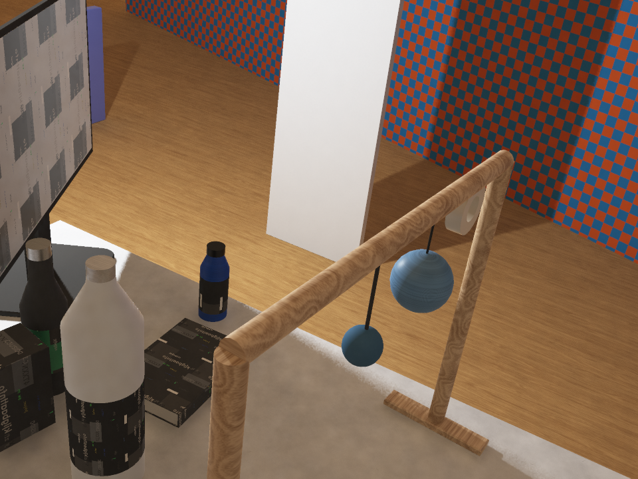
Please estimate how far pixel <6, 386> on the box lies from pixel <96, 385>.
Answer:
Measured point to point, pixel <6, 386> on the box and pixel <96, 385> are 17.1 centimeters apart.
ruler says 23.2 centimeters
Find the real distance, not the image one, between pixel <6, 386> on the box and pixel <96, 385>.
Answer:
The direct distance between pixel <6, 386> on the box and pixel <96, 385> works out to 23.2 centimeters.
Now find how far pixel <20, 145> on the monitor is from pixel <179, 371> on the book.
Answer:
As the crow flies, pixel <179, 371> on the book to pixel <20, 145> on the monitor is 53.6 centimeters.
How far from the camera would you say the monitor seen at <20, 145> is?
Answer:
The monitor seen at <20, 145> sits 139.7 centimeters from the camera.
